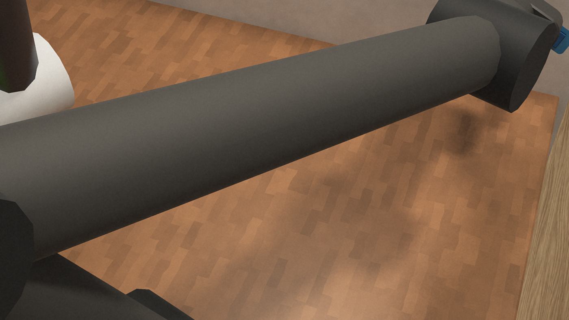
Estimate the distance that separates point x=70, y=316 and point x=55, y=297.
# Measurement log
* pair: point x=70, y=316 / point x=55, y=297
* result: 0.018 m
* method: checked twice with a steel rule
0.018 m, going by the figure you gave.
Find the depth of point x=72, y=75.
That's 0.965 m.
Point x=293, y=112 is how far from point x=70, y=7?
Straight line: 0.707 m.
